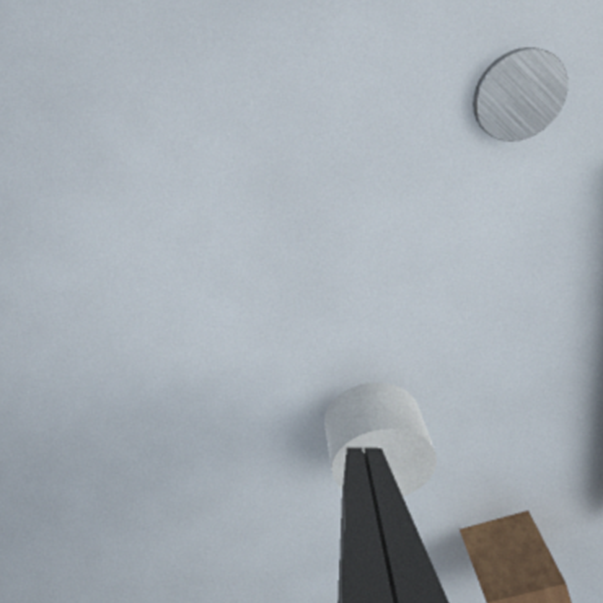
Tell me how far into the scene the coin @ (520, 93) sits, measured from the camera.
0.103 m.
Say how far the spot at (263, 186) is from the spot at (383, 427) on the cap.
0.067 m.
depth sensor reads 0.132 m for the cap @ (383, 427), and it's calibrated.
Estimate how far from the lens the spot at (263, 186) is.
0.111 m.
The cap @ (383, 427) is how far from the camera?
0.132 m.
